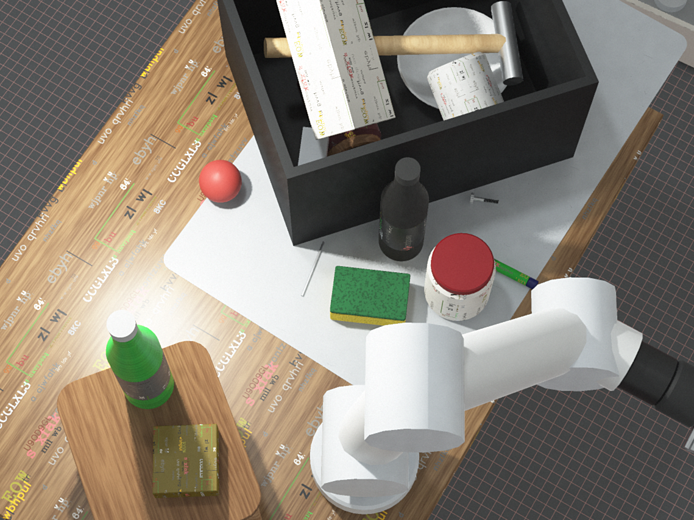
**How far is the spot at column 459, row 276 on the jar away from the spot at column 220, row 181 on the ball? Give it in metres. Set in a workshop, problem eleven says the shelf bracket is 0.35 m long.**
Going straight from the spot at column 459, row 276 on the jar to the spot at column 220, row 181 on the ball covers 0.35 m.

